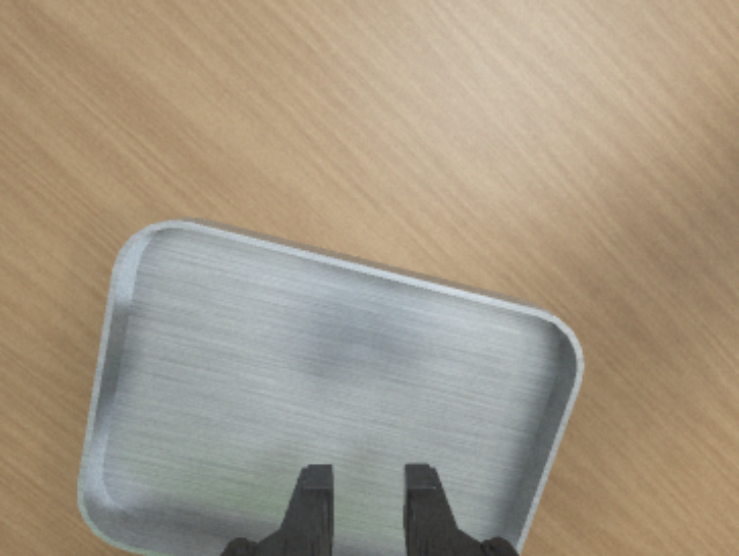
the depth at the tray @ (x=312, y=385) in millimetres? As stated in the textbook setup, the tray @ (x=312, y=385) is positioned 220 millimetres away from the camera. 220 millimetres.
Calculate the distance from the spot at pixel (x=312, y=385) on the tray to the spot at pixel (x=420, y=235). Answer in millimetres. 81 millimetres.
